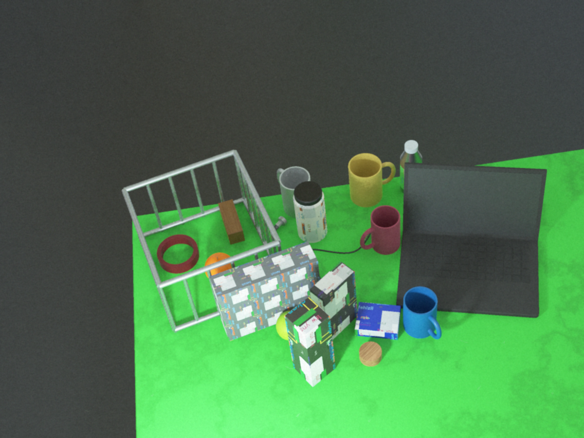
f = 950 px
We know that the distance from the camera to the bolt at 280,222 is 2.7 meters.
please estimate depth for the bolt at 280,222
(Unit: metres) 2.7
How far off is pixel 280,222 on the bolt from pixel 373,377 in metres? 0.55
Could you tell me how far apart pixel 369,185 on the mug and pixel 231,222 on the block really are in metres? 0.4
